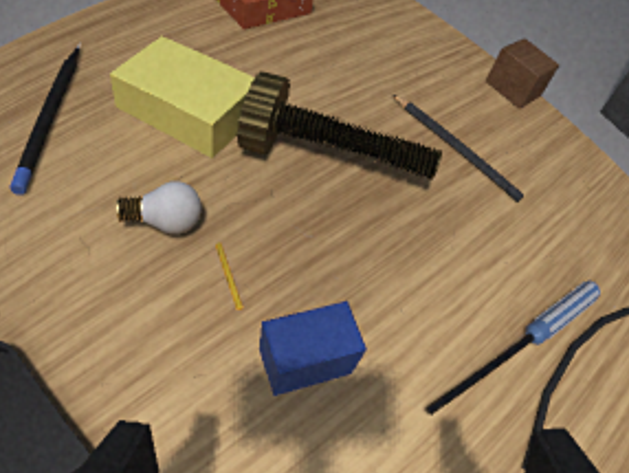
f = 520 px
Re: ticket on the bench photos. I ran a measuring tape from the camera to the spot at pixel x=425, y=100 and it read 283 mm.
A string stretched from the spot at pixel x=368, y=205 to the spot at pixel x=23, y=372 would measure 160 mm.
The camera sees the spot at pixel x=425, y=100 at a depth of 283 mm.
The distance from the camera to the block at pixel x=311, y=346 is 165 mm.
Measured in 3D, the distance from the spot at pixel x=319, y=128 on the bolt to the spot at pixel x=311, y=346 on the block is 103 mm.
